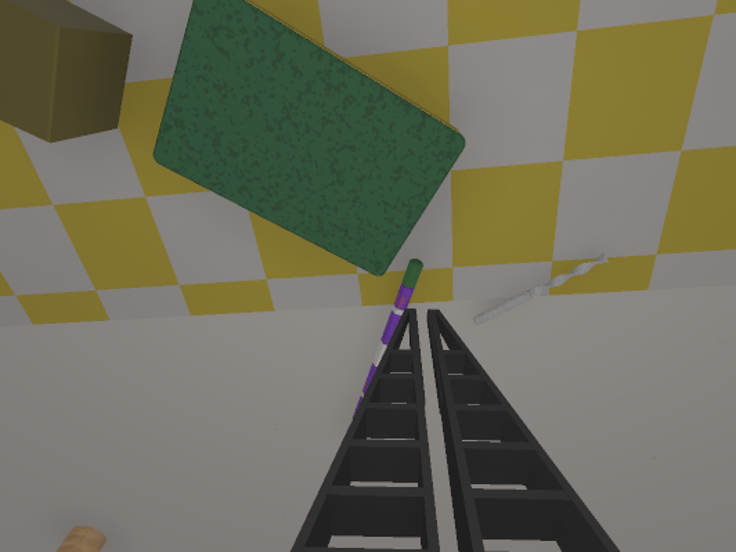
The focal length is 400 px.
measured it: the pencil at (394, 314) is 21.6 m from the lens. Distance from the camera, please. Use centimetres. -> 21.6 m can't be right. It looks like about 21.6 cm.
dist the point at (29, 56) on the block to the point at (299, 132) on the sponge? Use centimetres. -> ~9.1 cm
